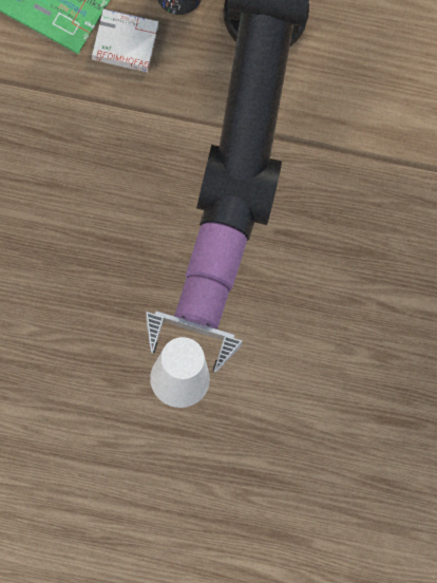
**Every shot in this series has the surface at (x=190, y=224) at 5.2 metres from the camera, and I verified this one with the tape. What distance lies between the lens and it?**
Using the given value, 5.2 metres.

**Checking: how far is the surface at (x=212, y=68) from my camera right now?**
4.3 metres.

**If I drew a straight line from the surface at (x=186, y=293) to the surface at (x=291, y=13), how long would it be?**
Straight line: 0.5 metres.

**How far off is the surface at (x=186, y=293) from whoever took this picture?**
That's 4.1 metres.

